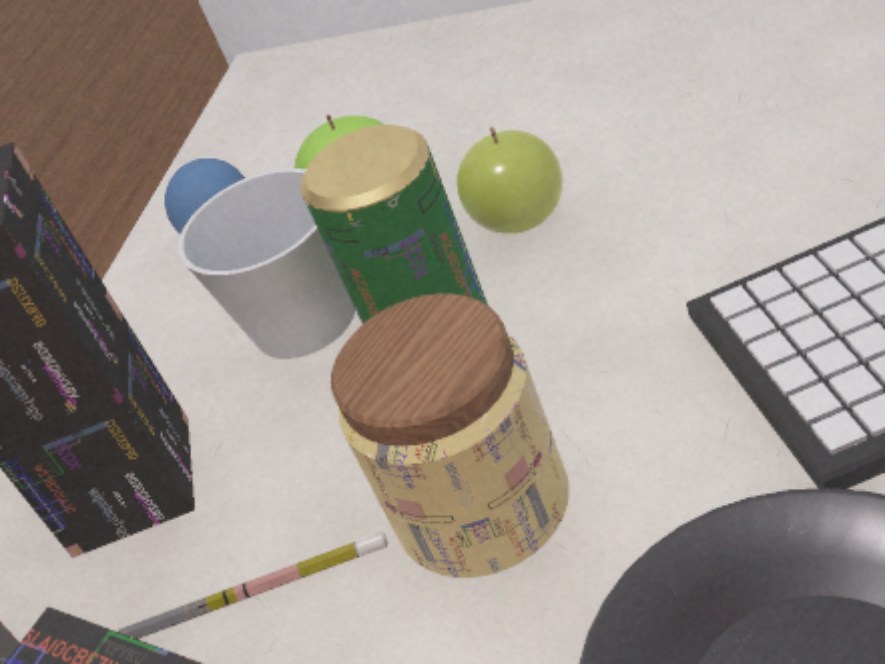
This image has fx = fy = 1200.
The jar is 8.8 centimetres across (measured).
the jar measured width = 8.8 centimetres
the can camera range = 64 centimetres
